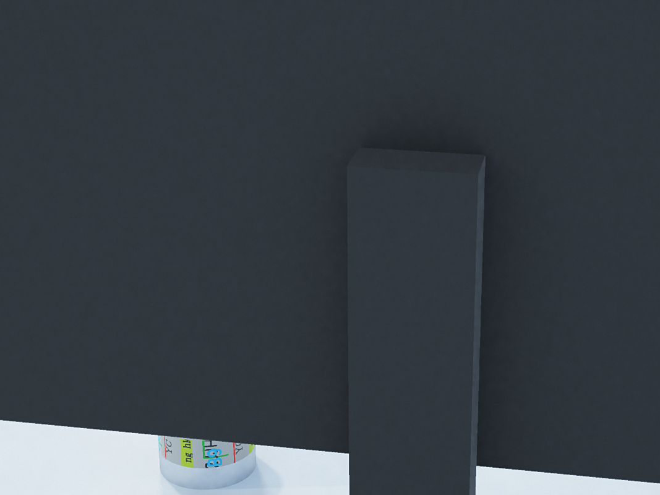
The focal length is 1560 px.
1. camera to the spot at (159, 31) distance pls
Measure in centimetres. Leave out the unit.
67.5
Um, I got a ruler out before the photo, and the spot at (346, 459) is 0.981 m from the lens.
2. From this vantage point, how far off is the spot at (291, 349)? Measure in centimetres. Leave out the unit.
72
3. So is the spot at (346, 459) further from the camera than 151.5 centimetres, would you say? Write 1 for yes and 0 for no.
0
